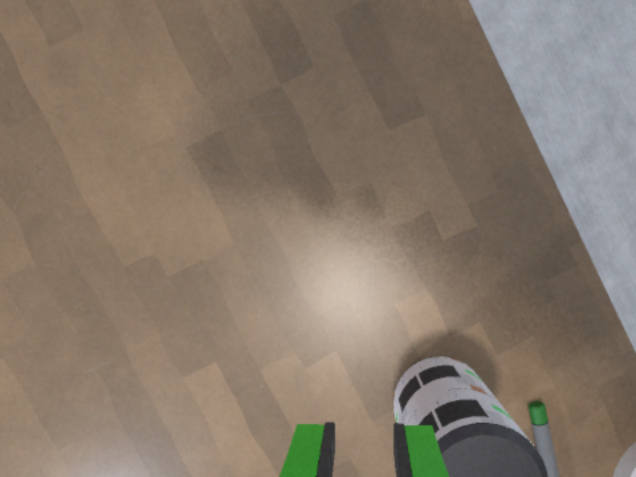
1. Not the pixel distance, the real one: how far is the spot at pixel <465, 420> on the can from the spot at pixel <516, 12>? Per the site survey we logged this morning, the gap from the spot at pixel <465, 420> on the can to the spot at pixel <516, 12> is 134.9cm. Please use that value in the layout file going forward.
134.9cm
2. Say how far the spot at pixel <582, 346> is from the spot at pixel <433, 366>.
15.1cm
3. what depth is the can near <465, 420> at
34cm
